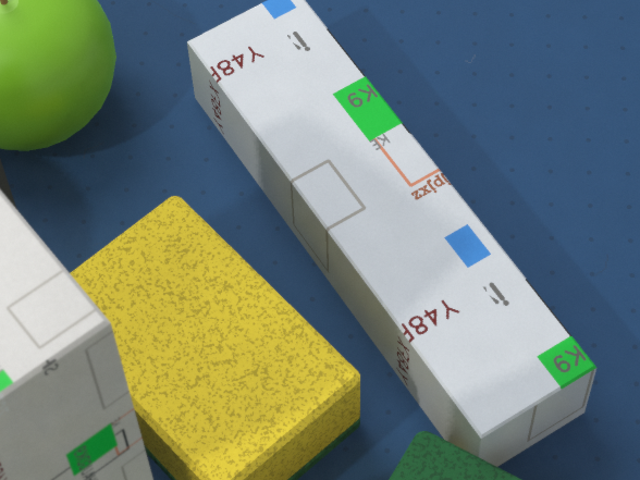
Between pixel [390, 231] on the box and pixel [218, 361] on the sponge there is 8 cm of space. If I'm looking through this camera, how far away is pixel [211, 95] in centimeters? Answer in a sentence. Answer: In camera coordinates, pixel [211, 95] has a depth of 68.7 centimeters.
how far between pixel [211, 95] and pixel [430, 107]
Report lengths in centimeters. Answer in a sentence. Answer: In the real scene, pixel [211, 95] and pixel [430, 107] are separated by 9 centimeters, point to point.
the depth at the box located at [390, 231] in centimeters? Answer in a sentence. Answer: Measured from the camera, the box located at [390, 231] is 63.6 centimeters away.
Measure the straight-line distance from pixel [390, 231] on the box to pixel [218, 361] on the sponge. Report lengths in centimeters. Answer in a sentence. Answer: Pixel [390, 231] on the box and pixel [218, 361] on the sponge are 8 centimeters apart.
